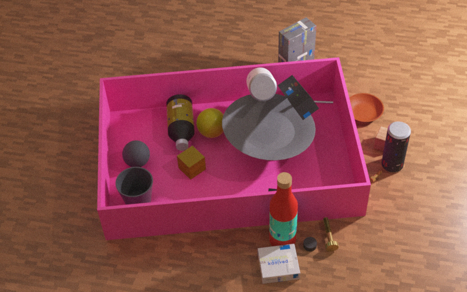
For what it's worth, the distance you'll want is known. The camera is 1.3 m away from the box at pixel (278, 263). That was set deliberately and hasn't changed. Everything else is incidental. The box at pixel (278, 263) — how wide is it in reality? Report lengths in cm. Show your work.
Distance from the camera: about 130.0 cm (given)
Endpoints: (259, 266), (297, 261)
Size in the image = sqrt((297 - 259)^2 + (266 - 261)^2) = 38 px
Focal length: about 800 px
Physical size = distance from the camera * size in the image / focal length = 130.0 * 38 / 800 = 6.2 cm
